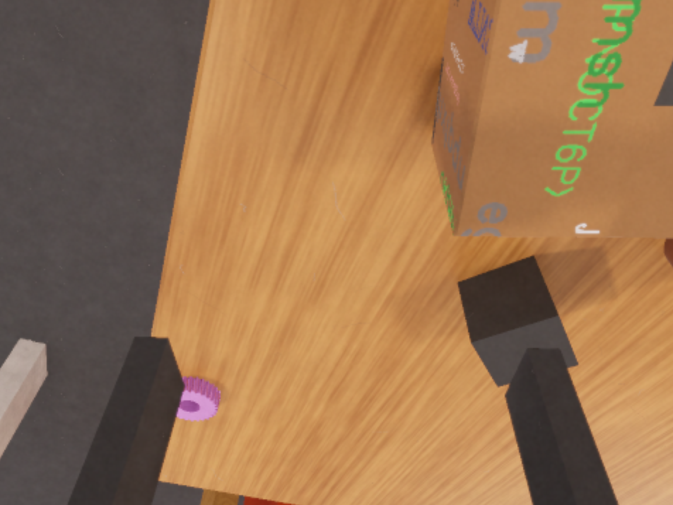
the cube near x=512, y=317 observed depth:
0.2 metres
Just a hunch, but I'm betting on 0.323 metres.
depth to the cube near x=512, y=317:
0.2 metres
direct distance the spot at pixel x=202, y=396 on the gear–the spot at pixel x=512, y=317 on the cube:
0.178 metres
